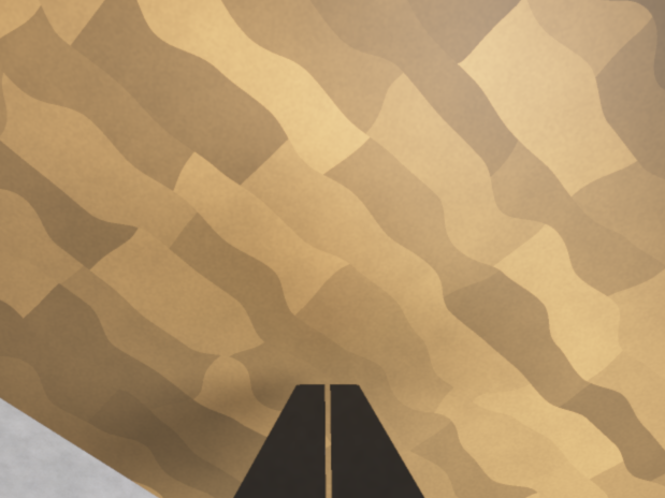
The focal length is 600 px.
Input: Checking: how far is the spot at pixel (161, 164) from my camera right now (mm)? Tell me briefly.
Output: I'd say 108 millimetres.
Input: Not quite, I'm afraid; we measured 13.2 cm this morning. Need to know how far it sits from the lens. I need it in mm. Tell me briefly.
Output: That's 132 millimetres.
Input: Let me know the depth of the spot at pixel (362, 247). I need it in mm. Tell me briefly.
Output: It's 143 millimetres away.
